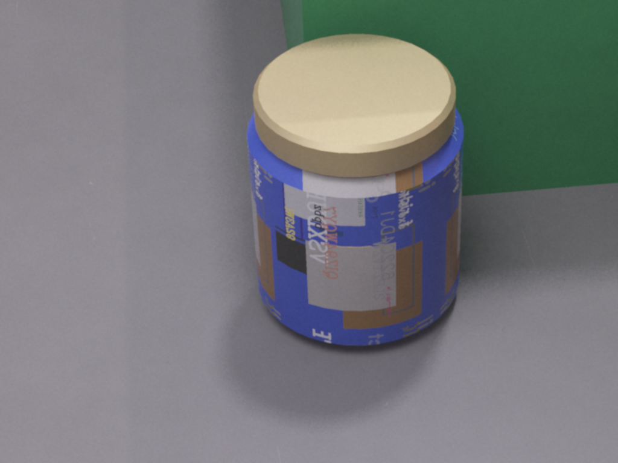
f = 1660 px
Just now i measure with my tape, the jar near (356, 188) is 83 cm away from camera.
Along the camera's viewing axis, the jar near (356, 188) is 83 cm out.
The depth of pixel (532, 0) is 92 cm.
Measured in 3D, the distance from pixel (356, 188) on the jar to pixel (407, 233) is 4 cm.
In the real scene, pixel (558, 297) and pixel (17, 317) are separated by 30 cm, point to point.
